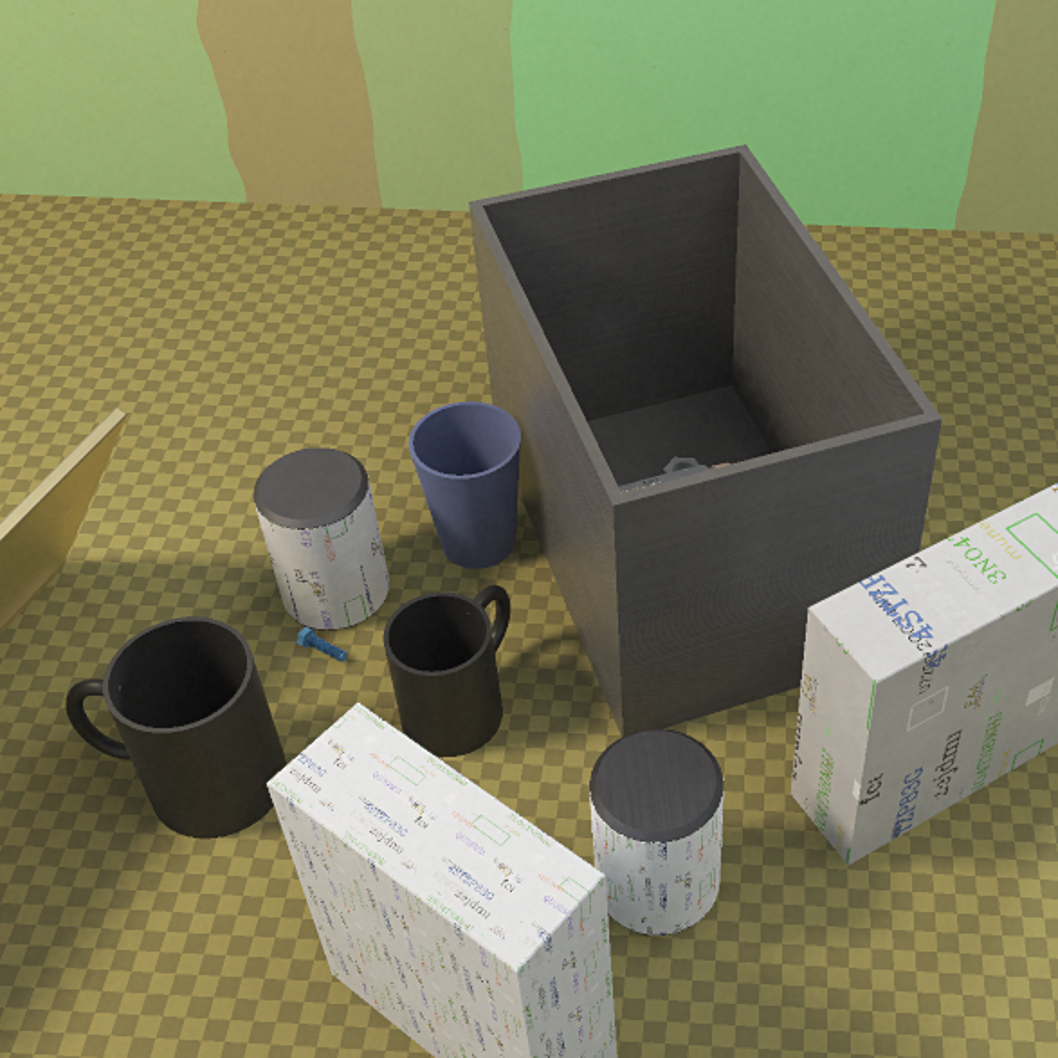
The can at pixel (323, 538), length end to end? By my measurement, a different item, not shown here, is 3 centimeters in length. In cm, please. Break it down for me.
Depth ≈ 103.5 cm
Edge pixels: (301, 449), (345, 628)
Size in the image = √((345 - 301)² + (628 - 449)²) = 184 px
Focal length ≈ 1540 px
Real size = depth · size in the image / focal length = 103.5 · 184 / 1540 = 12.4 cm
